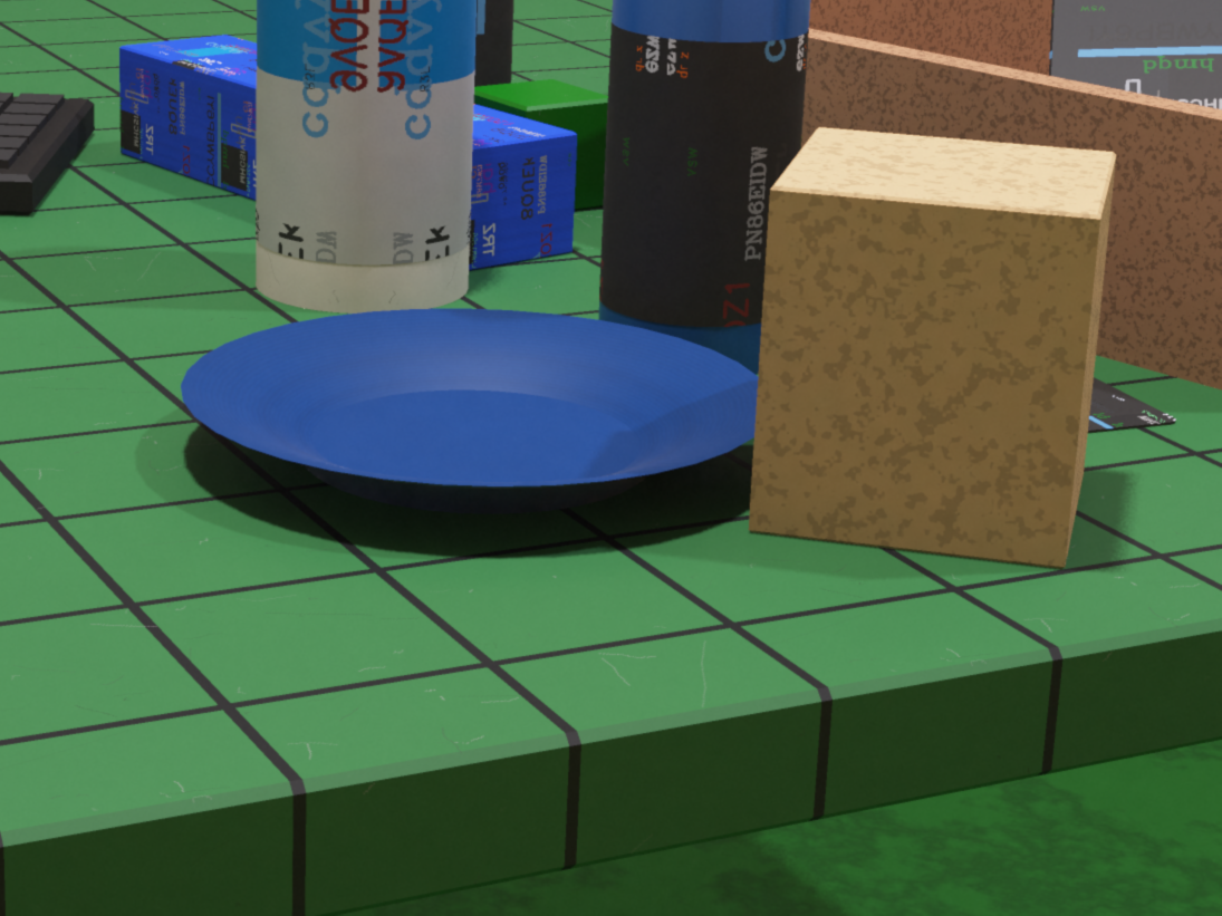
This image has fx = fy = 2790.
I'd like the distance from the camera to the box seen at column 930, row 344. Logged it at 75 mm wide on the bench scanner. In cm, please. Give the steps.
True size ≈ 7.5 cm (from the question)
Edges: (762, 327), (1093, 361)
Apparent size = √((1093 − 762)² + (361 − 327)²) = 333 px
Depth = focal length × true size / apparent size = 2790 × 7.5 / 333 = 62.8 cm
